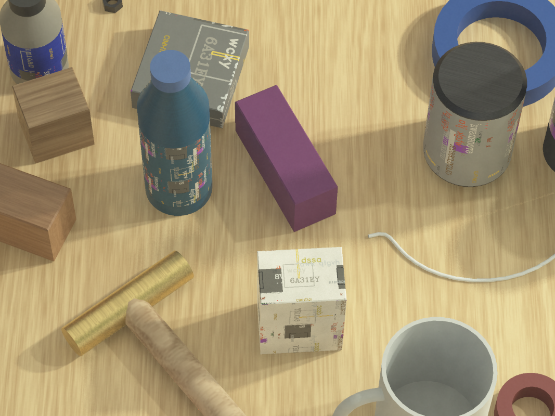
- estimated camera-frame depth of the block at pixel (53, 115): 5 feet
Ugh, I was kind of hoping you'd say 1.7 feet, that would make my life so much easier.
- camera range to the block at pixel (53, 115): 5 feet
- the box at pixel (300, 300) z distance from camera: 4.6 feet
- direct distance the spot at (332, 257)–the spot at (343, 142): 0.6 feet
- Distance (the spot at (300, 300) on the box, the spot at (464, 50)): 0.8 feet
